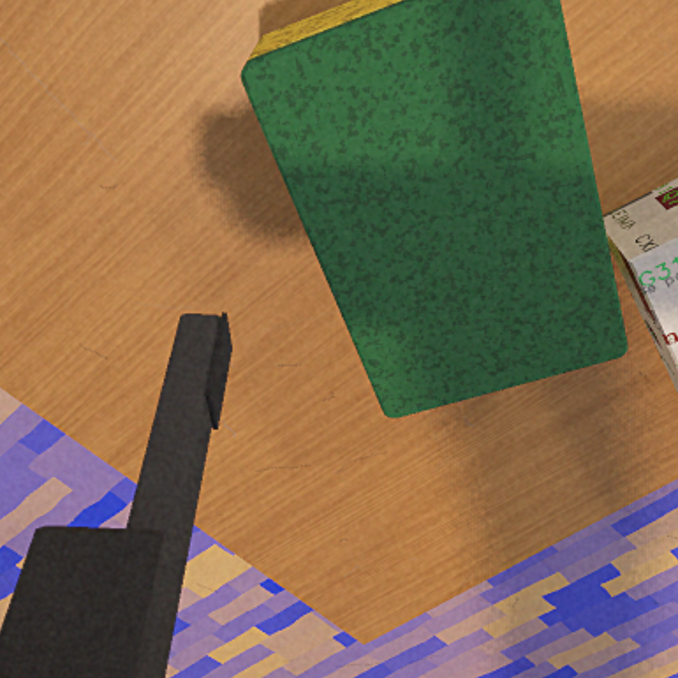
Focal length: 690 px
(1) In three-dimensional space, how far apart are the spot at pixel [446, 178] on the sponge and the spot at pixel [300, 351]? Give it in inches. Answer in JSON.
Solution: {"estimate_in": 3.6}
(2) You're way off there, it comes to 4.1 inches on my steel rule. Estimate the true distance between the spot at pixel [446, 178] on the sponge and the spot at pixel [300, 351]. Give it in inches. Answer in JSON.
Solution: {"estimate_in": 4.1}
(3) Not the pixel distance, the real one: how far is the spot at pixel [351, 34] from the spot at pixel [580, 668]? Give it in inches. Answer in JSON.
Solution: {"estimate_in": 13.6}
